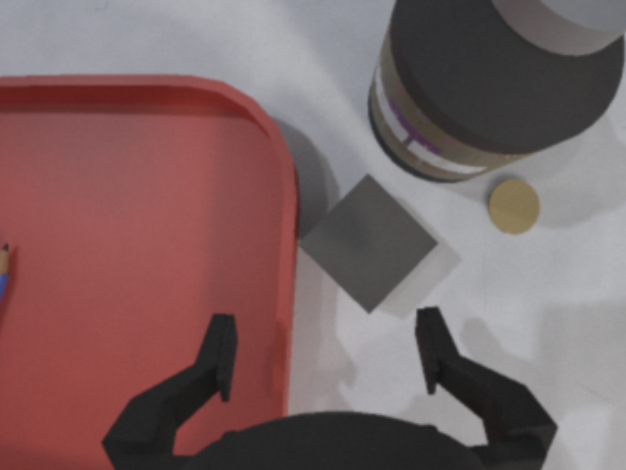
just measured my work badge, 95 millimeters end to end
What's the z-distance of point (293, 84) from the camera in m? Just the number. 0.194
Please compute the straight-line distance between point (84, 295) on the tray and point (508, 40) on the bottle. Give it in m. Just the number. 0.169
